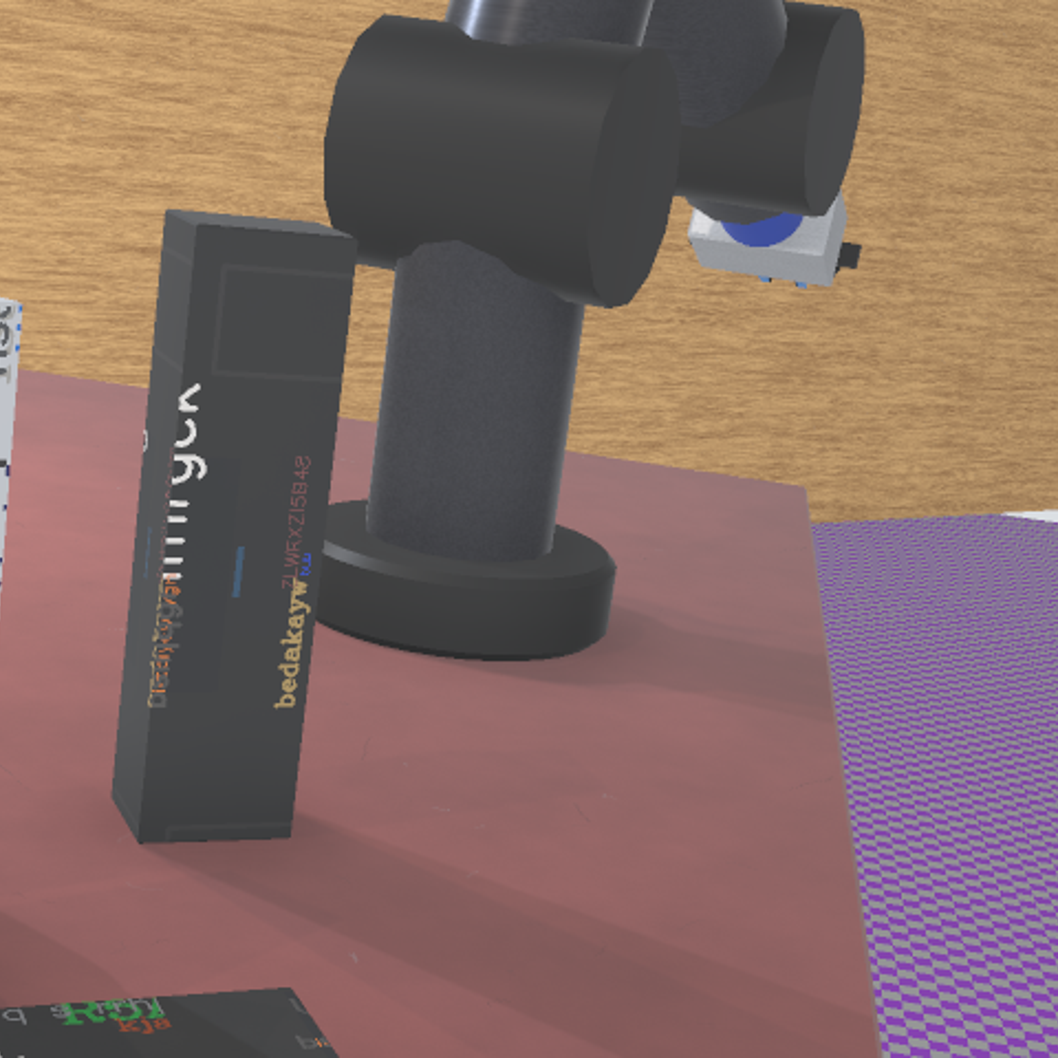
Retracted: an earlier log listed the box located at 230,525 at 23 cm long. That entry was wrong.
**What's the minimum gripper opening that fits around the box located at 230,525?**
5.4 cm

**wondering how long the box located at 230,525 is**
18.5 cm

